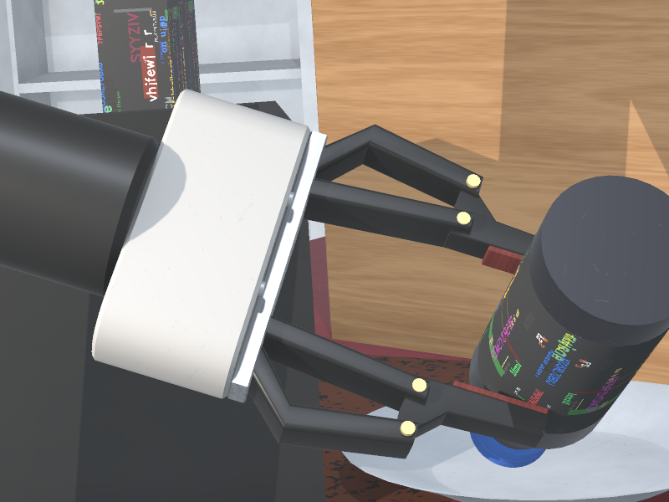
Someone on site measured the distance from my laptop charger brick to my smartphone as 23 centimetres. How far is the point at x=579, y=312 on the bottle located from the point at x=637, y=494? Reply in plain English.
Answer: Measured point to point, the point at x=579, y=312 on the bottle and the point at x=637, y=494 are 46.7 centimetres apart.
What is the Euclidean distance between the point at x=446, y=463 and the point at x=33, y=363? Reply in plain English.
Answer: Measured in 3D, the distance from the point at x=446, y=463 to the point at x=33, y=363 is 27 centimetres.
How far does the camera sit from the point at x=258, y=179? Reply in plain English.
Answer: The point at x=258, y=179 has a depth from the camera of 57.8 centimetres.
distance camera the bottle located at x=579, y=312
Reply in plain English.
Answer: The z-distance from the camera to the bottle located at x=579, y=312 is 51.1 centimetres.
